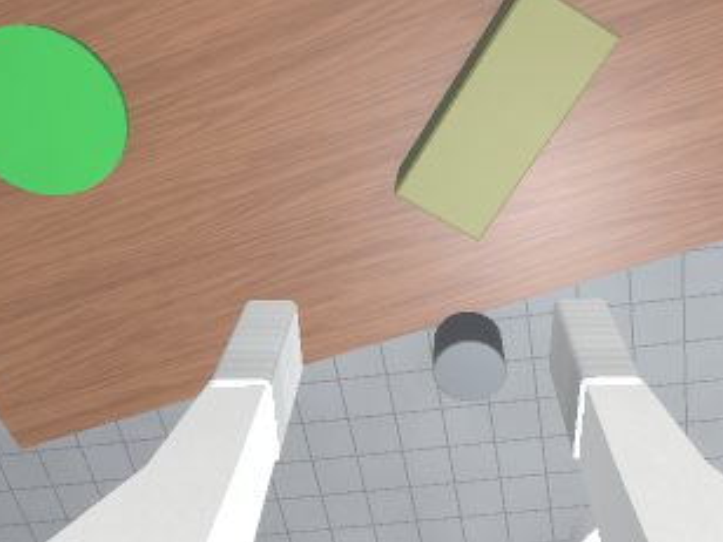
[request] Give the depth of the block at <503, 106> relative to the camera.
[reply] The depth of the block at <503, 106> is 273 mm.
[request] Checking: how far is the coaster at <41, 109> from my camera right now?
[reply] Along the camera's viewing axis, the coaster at <41, 109> is 337 mm out.
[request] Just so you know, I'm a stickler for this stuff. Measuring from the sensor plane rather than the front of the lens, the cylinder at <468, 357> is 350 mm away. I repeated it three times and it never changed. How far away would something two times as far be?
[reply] That comes to 700 mm.
